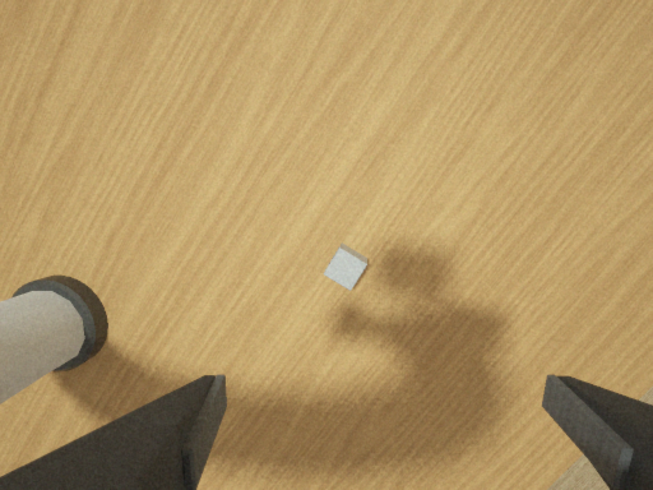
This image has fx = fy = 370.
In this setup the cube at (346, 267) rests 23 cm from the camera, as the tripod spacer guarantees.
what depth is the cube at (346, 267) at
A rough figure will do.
23 cm.
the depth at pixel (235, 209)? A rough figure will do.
Around 25 cm.
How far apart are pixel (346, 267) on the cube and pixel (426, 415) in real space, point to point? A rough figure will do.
Around 13 cm.
